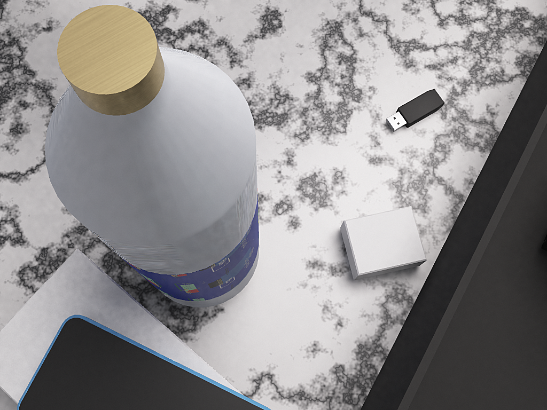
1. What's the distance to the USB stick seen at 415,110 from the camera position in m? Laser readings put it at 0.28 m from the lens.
0.28
